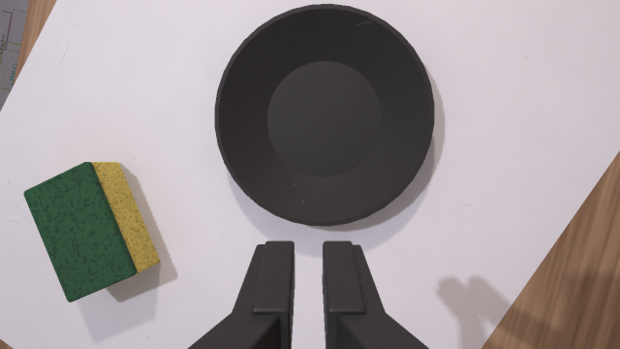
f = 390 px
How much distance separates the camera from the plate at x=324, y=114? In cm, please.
27.9 cm, roughly.
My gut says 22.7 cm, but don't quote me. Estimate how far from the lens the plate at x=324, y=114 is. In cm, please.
The camera is 27.9 cm from the plate at x=324, y=114.
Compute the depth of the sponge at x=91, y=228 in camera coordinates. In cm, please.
It's 27 cm away.
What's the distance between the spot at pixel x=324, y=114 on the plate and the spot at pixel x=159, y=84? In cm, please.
Around 12.9 cm, point to point.
